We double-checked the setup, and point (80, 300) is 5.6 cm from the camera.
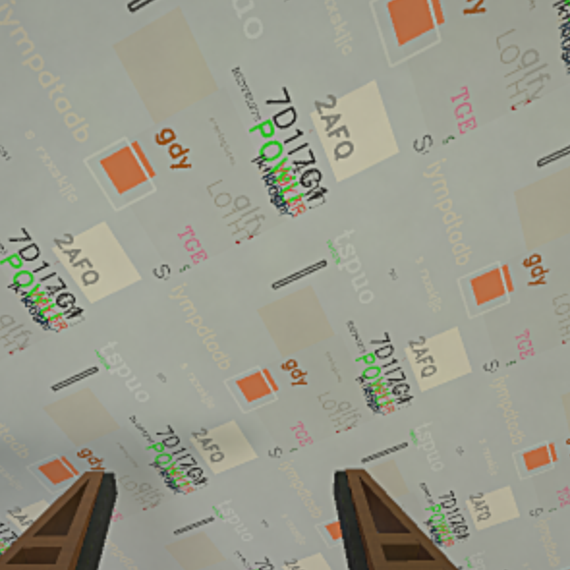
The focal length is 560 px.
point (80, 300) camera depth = 5.6 cm
